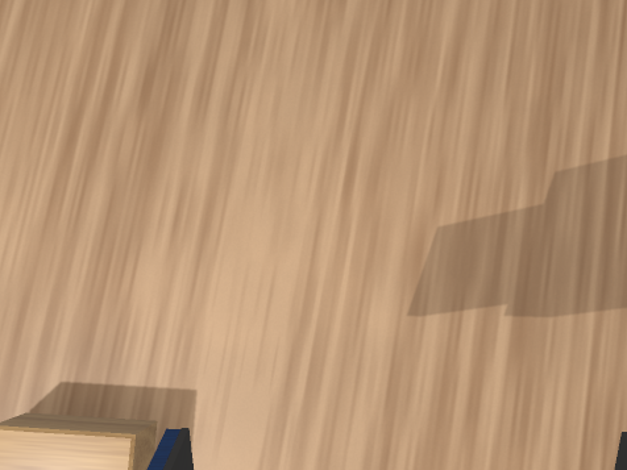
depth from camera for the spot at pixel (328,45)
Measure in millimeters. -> About 223 mm.
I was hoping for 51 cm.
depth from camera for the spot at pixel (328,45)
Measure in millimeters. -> Around 223 mm.
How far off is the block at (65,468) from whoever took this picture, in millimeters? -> Looks like 201 mm.
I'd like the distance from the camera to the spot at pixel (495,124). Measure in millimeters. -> Approximately 212 mm.
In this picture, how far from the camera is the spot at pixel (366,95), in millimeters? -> It's roughly 220 mm from the lens.
